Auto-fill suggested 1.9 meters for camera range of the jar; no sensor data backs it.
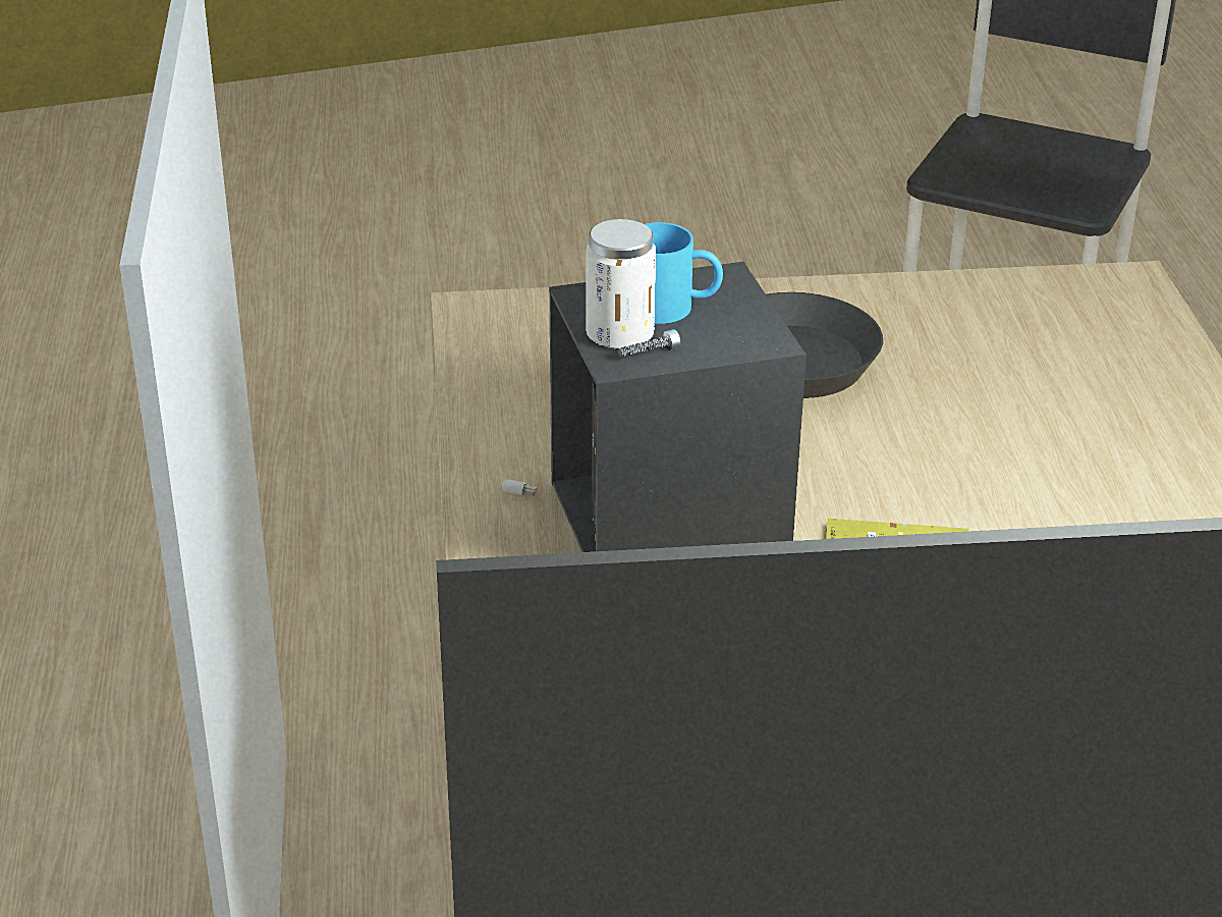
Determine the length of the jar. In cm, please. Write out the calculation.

Depth ≈ 239.0 cm
Opposite edges: (621, 219), (621, 346)
Apparent size = 346 − 219 = 127 px
Focal length ≈ 2070 px
Real size = depth × apparent size / focal length = 239.0 × 127 / 2070 = 14.7 cm
